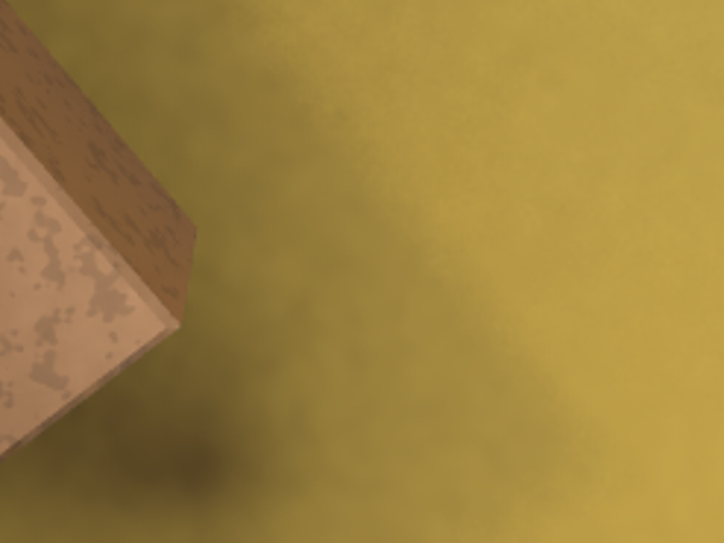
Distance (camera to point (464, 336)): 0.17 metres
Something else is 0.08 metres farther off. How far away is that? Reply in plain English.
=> That would be 0.25 metres.
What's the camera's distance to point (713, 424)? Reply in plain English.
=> Depth: 0.176 metres.
